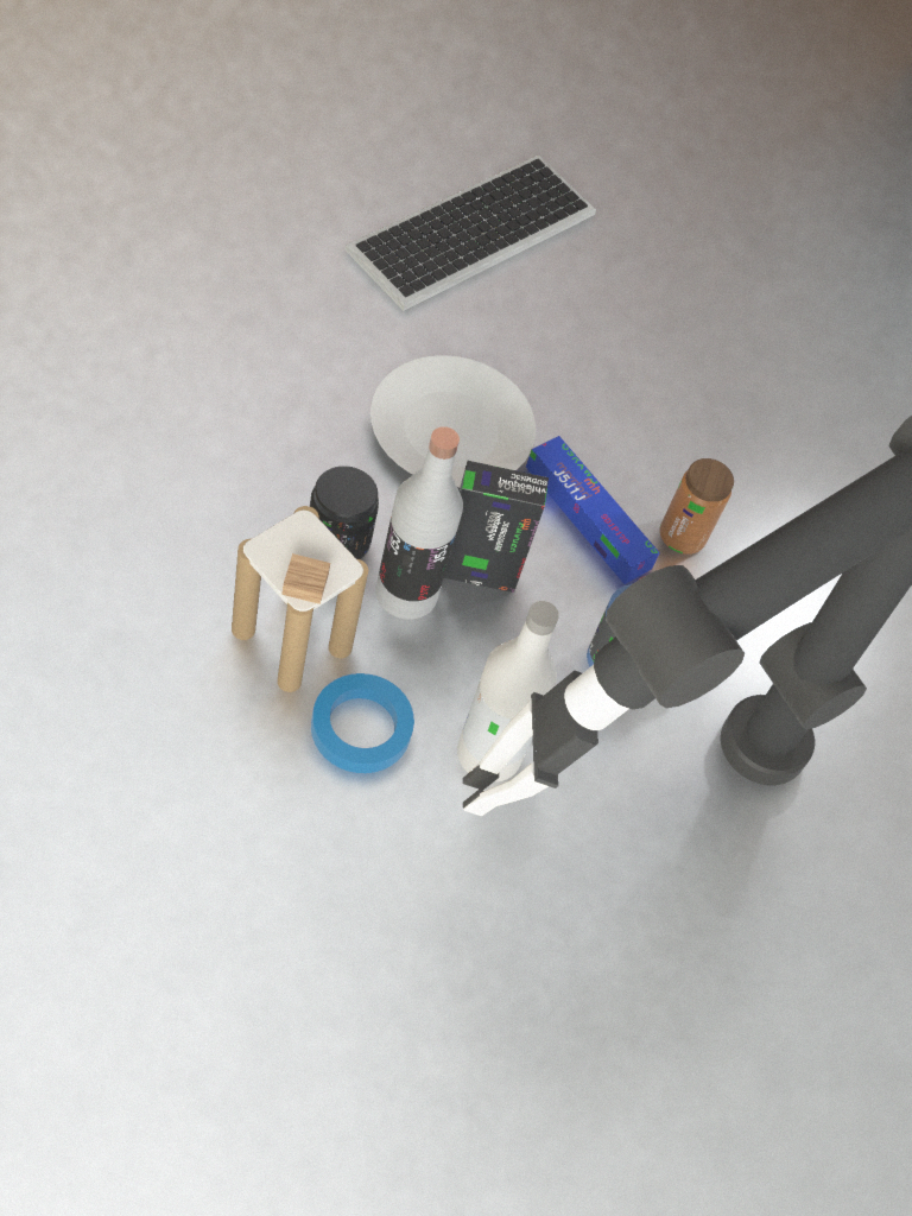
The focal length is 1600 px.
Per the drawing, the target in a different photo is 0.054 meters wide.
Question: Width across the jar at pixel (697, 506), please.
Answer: 0.06 meters

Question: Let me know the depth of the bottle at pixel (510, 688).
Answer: 1.65 meters

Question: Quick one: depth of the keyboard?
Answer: 2.24 meters

